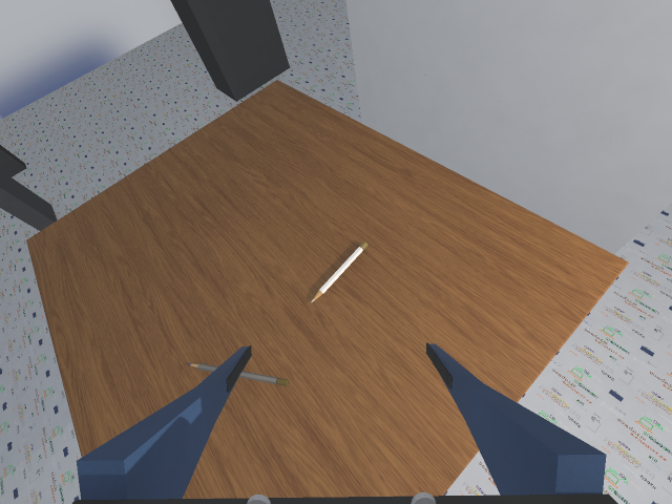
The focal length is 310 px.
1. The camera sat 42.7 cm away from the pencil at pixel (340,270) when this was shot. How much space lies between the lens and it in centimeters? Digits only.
42.7
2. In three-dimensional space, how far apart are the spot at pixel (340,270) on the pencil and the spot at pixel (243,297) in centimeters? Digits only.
14.8
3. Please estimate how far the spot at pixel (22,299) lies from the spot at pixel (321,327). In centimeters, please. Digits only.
229.5
